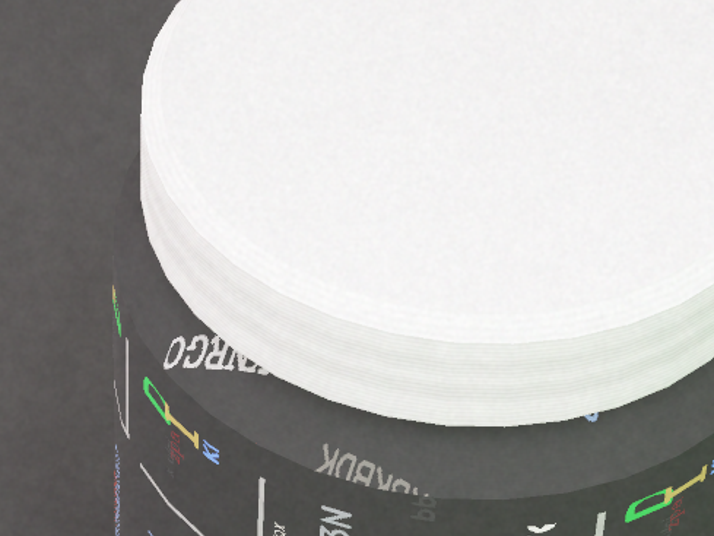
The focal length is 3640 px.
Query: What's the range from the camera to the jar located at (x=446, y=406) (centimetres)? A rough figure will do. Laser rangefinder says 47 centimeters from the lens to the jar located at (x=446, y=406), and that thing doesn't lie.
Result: 47 centimeters
